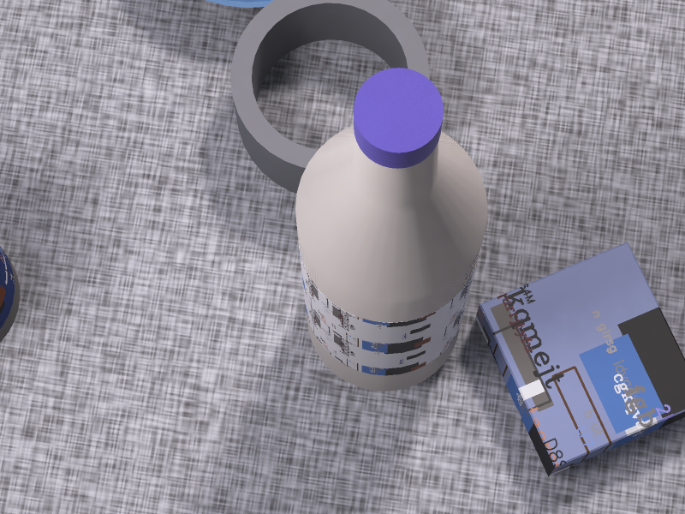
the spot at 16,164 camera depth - 91 centimeters.
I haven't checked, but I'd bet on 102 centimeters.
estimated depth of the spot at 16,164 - 91 centimeters.
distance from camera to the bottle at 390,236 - 67 centimeters.
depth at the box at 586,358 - 85 centimeters.
